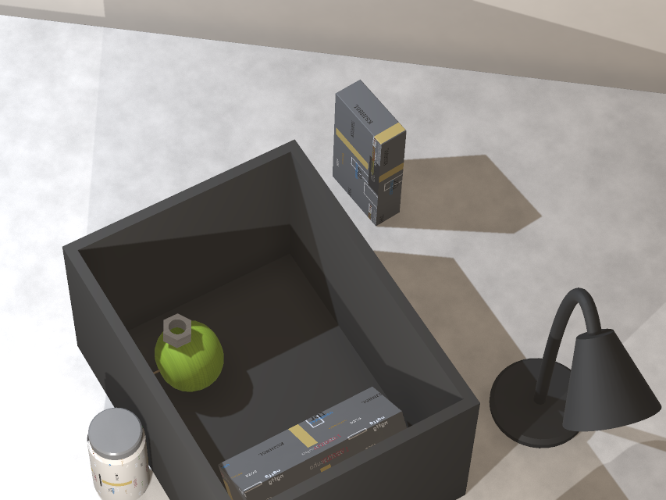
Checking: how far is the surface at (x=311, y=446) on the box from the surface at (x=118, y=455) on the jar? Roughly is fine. 0.2m
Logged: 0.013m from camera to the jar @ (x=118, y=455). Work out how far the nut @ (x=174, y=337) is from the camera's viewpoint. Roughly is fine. 2.5m
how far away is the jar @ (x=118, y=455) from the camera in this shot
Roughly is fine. 0.013m can't be right. It looks like about 2.4m.
